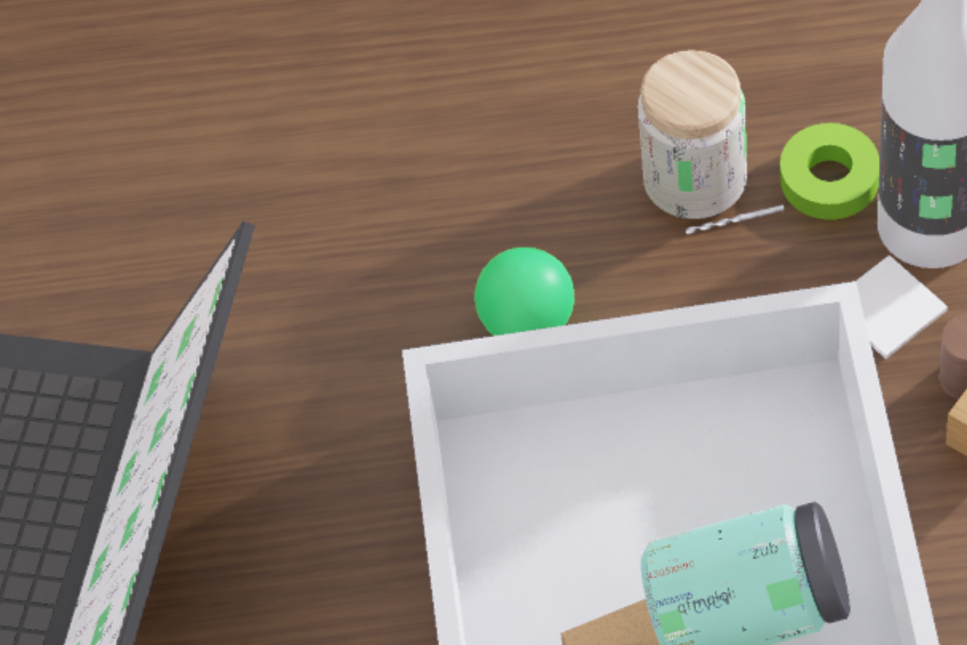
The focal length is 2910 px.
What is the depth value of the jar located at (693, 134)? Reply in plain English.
Depth: 1.95 meters.
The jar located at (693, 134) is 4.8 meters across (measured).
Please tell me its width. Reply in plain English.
That 4.8 meters doesn't fit this picture. I'd estimate 0.07 meters.
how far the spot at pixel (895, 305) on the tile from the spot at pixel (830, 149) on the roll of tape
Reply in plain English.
Estimated: 0.13 meters.
